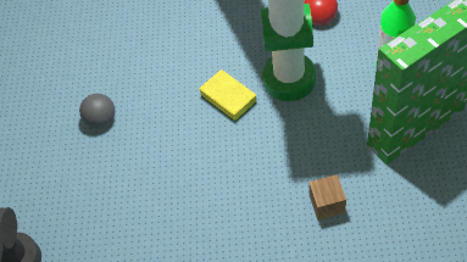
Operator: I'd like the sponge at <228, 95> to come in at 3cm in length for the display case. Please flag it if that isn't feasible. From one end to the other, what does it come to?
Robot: about 10cm
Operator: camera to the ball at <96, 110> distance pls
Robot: about 130cm
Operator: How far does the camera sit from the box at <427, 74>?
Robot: about 112cm
